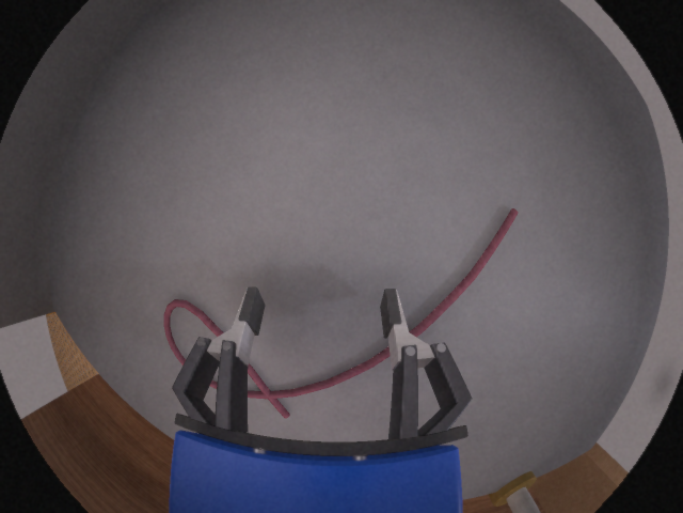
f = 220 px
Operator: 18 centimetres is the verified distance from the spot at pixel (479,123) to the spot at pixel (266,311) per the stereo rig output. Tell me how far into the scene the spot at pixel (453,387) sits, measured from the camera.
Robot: 6.6 centimetres
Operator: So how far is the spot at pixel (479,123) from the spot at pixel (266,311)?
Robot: 18 centimetres
